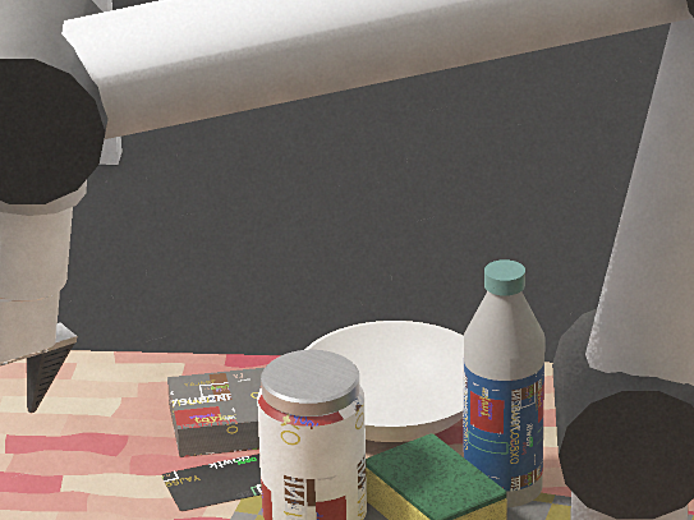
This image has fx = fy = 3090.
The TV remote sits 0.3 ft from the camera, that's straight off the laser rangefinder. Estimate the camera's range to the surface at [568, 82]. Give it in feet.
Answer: Roughly 15.5 ft from the viewpoint.
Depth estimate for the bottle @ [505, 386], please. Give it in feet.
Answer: The depth is 7.5 ft.
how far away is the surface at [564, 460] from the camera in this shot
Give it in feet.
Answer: 6.8 ft, roughly.
